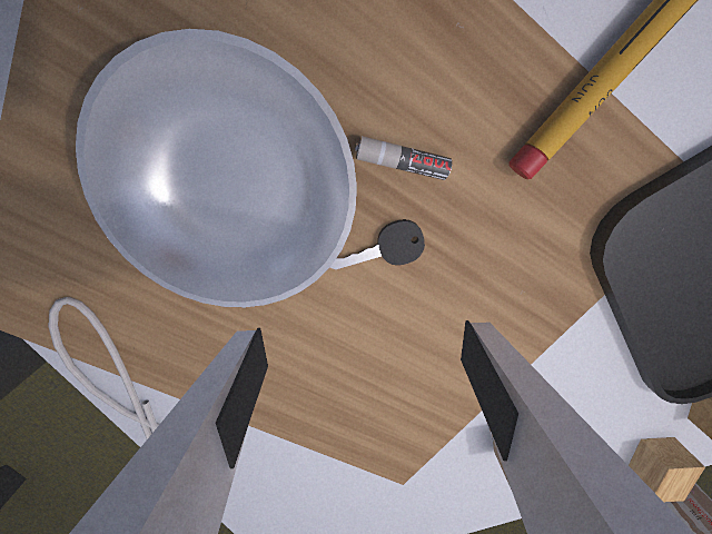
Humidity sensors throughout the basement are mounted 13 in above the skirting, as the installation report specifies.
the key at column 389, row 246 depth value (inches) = 7
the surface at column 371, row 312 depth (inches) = 8
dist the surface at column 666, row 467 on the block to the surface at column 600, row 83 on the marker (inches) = 10
